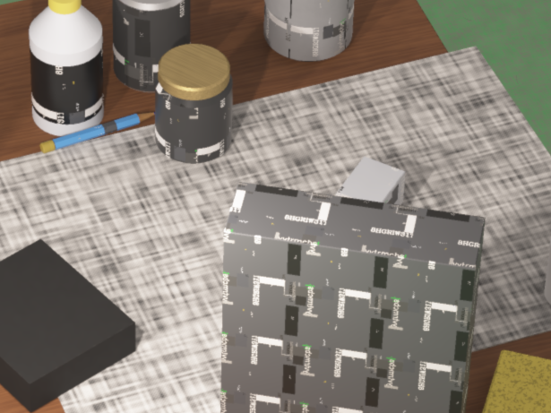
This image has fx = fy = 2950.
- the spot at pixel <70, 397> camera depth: 2.5m
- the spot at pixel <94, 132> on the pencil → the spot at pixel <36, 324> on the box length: 0.3m
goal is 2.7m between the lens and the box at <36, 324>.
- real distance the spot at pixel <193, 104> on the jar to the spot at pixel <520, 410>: 0.4m
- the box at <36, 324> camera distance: 2.5m
